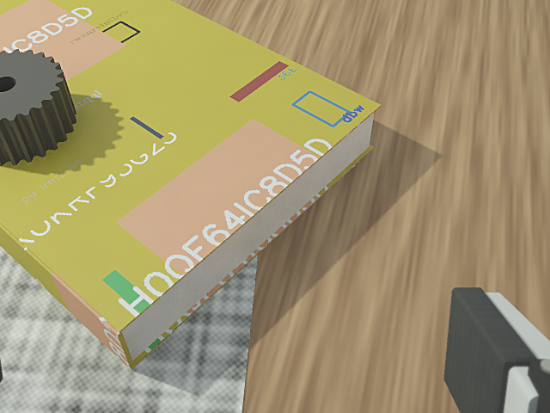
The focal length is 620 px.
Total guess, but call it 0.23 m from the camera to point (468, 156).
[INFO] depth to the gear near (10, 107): 0.247 m.
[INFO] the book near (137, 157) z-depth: 0.261 m.
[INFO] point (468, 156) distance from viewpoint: 0.299 m.
